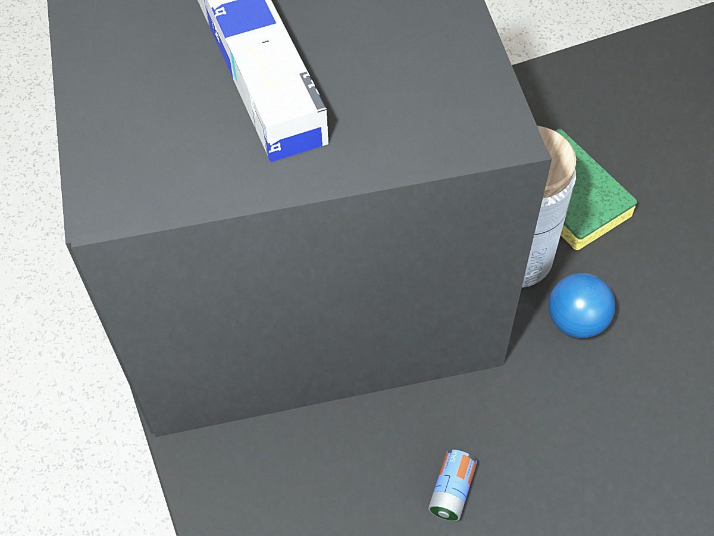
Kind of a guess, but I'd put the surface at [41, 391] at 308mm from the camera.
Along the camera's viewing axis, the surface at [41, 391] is 1540mm out.
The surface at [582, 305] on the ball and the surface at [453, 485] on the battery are 190mm apart.
